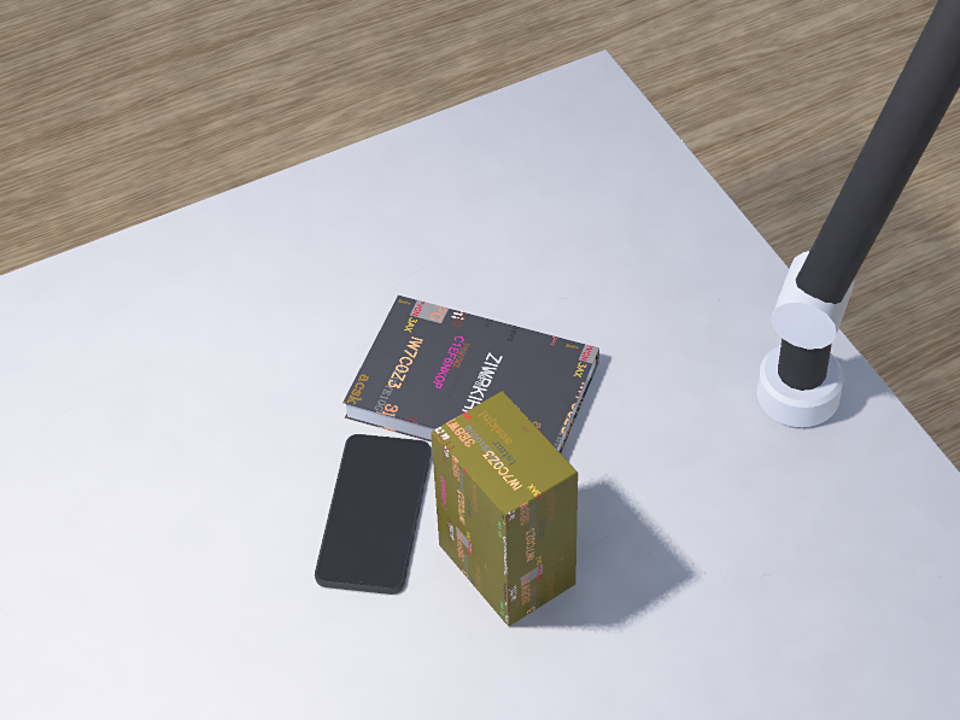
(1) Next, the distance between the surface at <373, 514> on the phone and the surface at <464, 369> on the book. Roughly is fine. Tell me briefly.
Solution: Approximately 16 cm.
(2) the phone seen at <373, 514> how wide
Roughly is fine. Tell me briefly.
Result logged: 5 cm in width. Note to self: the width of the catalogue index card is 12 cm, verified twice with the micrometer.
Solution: 5 cm wide.
